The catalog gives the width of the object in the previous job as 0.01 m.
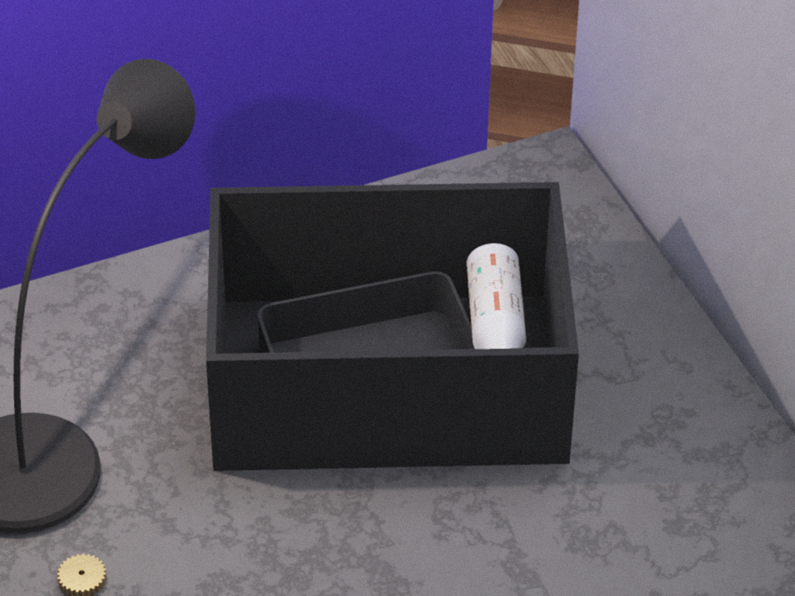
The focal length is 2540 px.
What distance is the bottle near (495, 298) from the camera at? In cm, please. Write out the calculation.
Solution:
Real span ≈ 5.5 cm
Edges: (470, 298), (521, 294)
Span in pixels = √((521 - 470)² + (298 - 294)²) = 51 px
Depth = focal length × real span / span in pixels = 2540 × 5.5 / 51 = 273.9 cm
